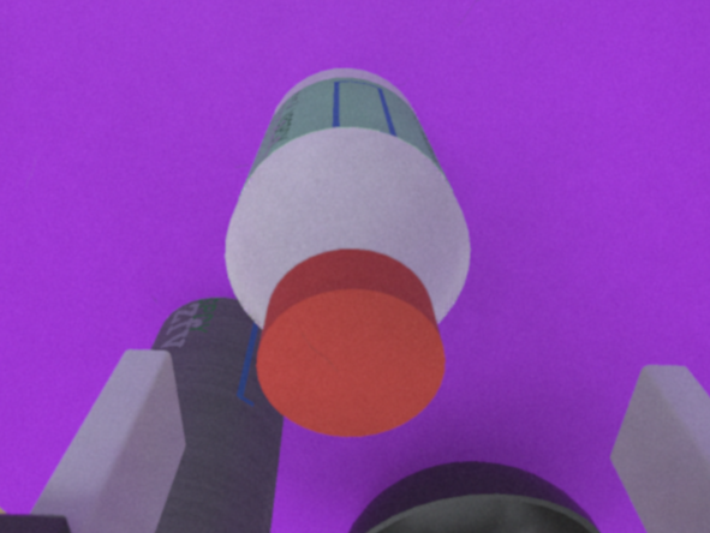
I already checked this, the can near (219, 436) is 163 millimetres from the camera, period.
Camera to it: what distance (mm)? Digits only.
163

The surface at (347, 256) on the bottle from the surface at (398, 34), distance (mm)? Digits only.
114

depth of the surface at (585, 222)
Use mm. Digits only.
216

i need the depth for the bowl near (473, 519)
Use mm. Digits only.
294

